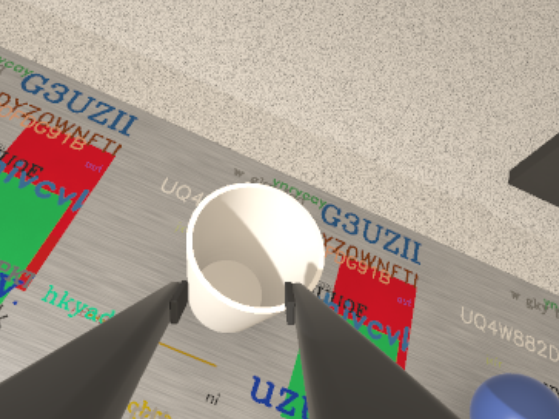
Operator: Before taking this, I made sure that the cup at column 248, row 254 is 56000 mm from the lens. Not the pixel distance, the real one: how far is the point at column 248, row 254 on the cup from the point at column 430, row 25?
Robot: about 2146 mm
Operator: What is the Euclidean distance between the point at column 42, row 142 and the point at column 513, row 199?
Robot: about 1749 mm
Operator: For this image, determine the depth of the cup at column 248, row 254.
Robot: That 56000 mm doesn't fit this picture. I'd estimate 307 mm.
